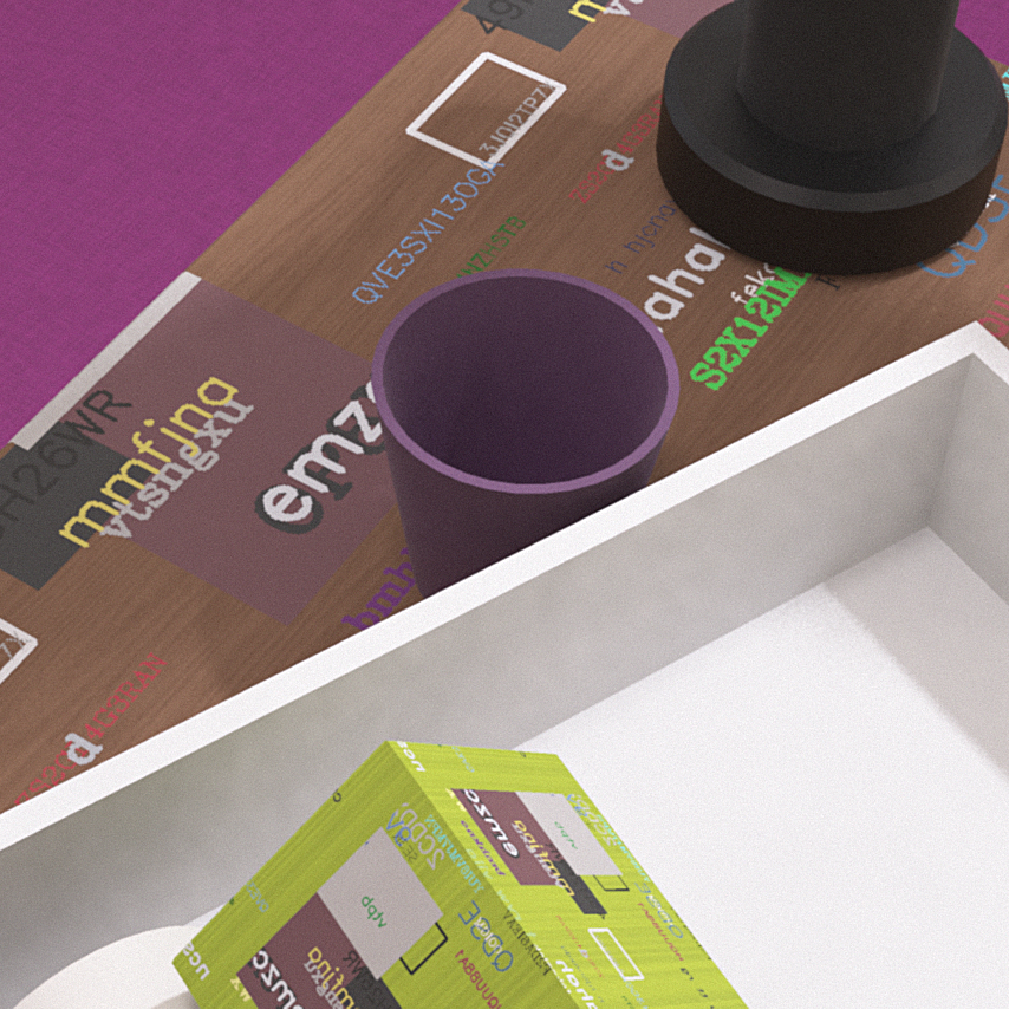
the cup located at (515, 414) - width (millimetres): 82
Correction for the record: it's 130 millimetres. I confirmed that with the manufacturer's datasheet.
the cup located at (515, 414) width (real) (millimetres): 130
